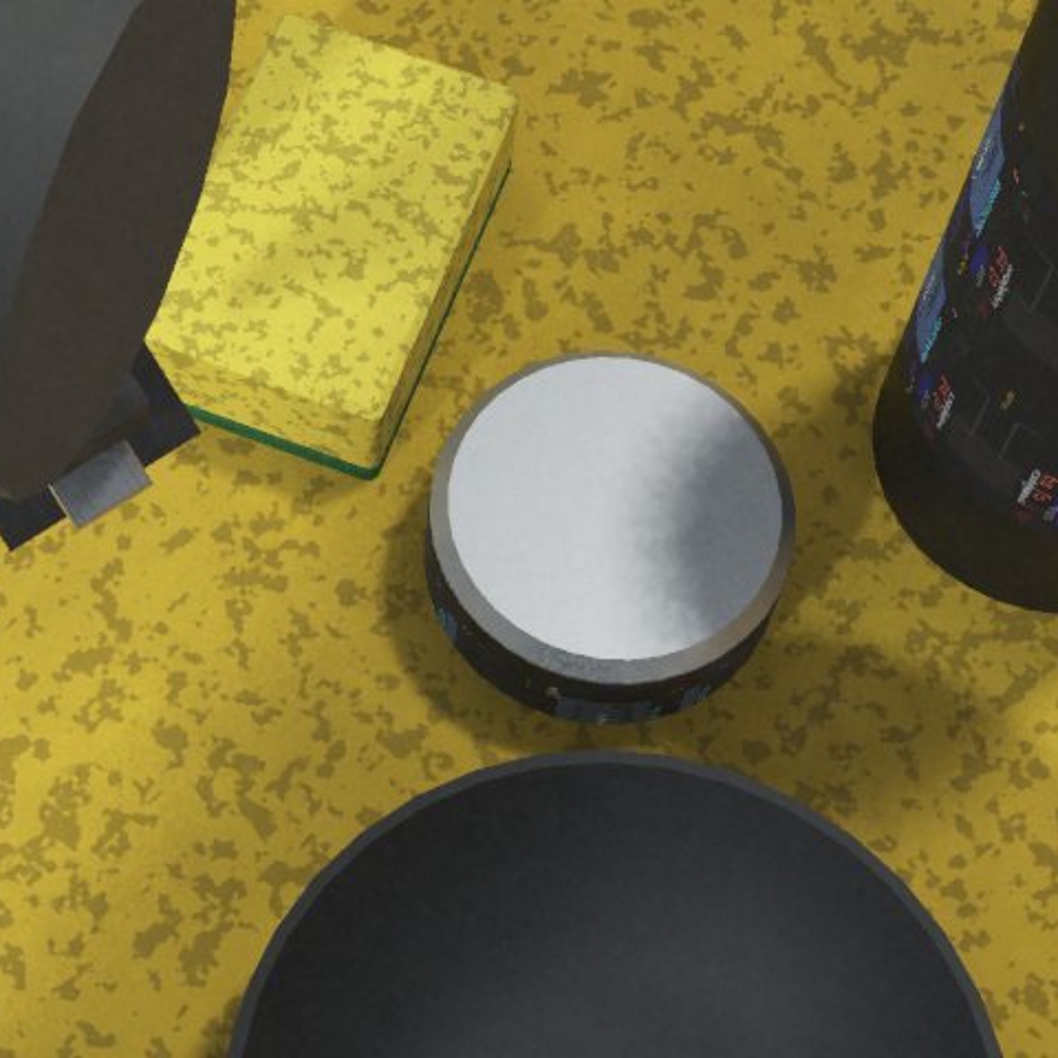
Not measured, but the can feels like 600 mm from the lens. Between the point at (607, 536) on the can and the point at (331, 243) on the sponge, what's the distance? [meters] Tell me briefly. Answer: Straight line: 0.099 m.
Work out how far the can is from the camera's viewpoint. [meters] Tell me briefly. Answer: 0.665 m, roughly.
